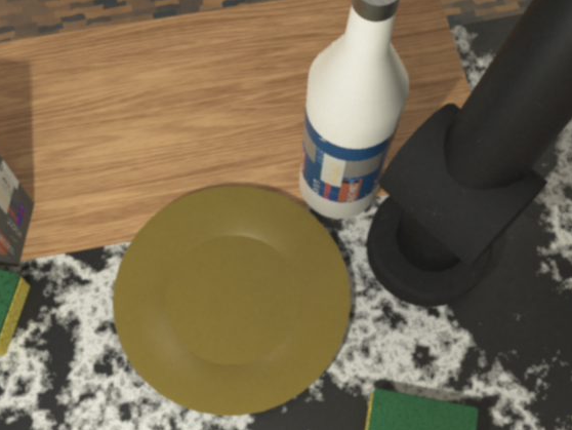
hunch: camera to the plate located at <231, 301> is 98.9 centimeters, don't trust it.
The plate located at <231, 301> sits 72.6 centimeters from the camera.
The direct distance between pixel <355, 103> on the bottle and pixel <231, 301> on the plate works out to 24 centimeters.
